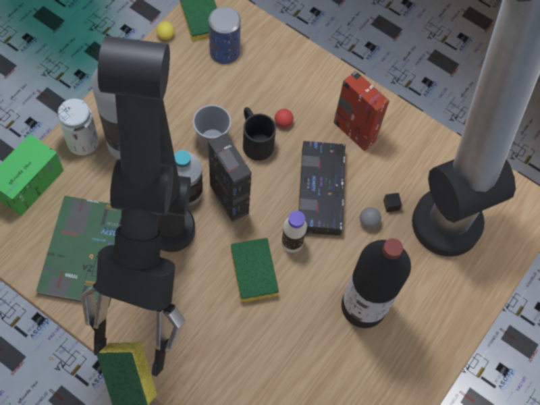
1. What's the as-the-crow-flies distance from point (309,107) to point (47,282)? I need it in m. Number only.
0.65
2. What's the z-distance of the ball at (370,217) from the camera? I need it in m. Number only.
1.65
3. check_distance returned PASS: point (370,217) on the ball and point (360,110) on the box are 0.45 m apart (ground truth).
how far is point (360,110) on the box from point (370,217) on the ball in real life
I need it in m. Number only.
0.45
